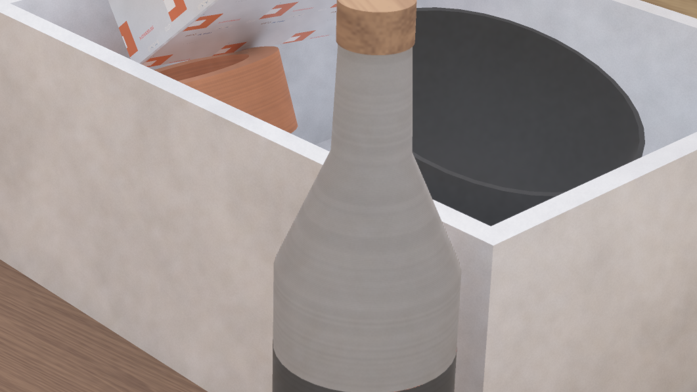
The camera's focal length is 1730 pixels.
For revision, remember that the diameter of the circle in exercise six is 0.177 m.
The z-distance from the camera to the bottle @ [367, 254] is 0.665 m.
